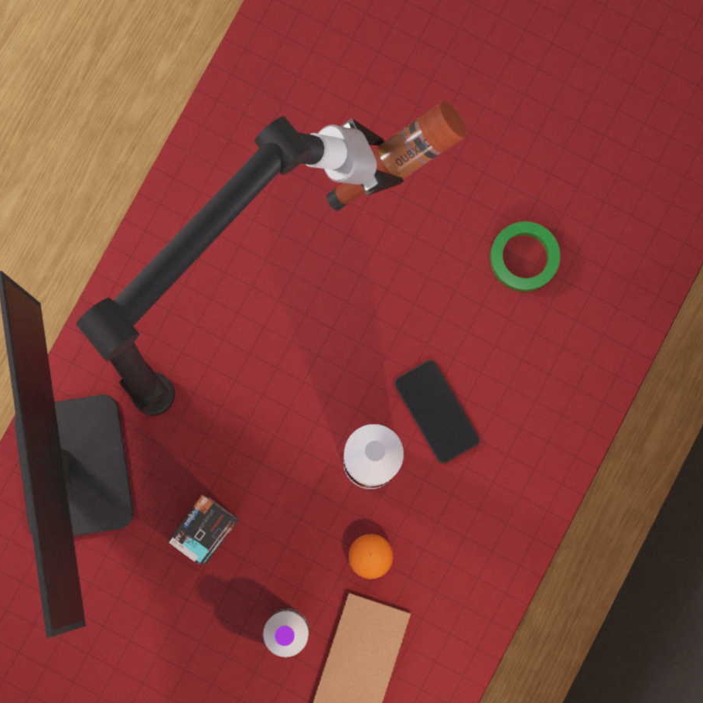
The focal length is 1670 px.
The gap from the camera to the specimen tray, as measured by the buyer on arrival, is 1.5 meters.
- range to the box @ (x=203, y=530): 2.54 meters
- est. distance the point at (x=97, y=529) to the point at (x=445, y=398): 0.6 meters
